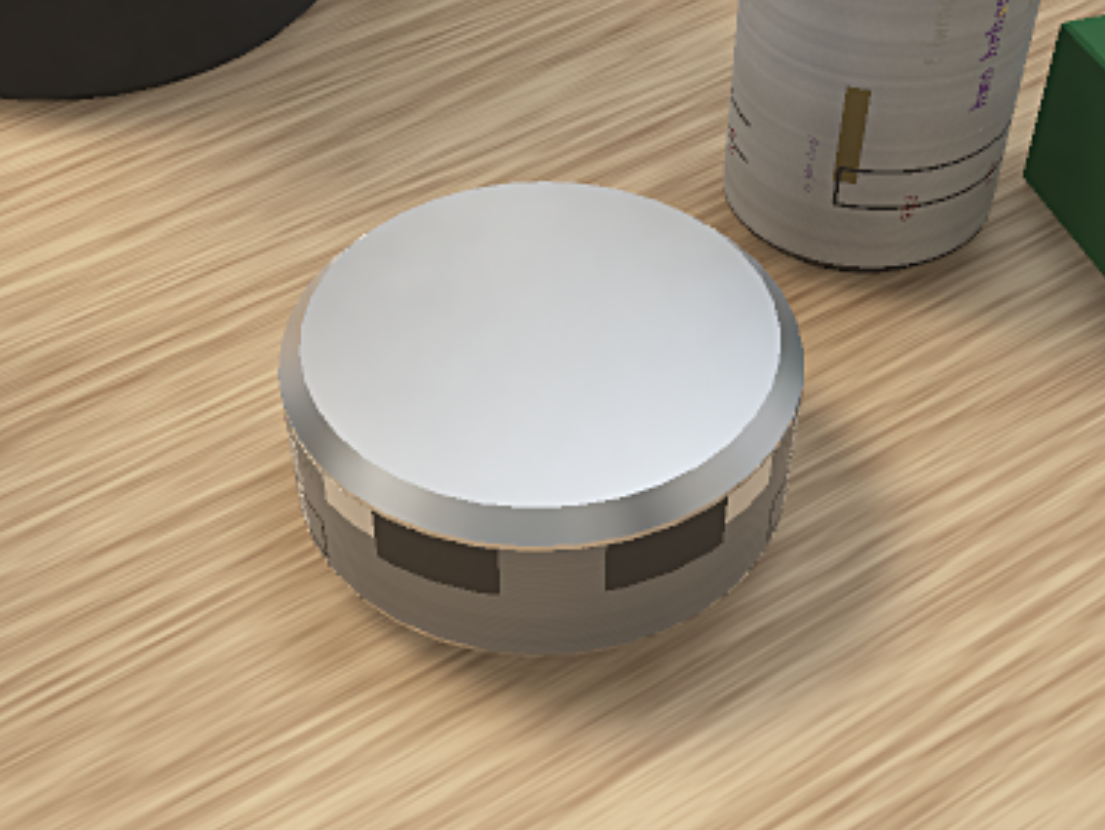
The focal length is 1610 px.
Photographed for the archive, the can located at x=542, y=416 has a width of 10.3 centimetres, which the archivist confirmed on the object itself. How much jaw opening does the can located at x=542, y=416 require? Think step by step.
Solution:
Real size = 10.3 cm (as stated)
Answer: 10.3 cm
